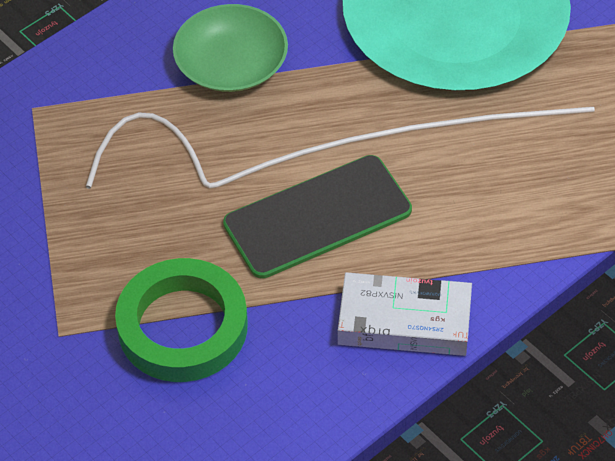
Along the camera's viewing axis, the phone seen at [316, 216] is 1.7 m out.
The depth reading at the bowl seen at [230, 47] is 1.8 m.
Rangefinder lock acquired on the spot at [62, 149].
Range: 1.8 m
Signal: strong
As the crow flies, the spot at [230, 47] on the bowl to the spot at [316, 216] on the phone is 0.2 m.
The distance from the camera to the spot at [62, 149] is 1.8 m.
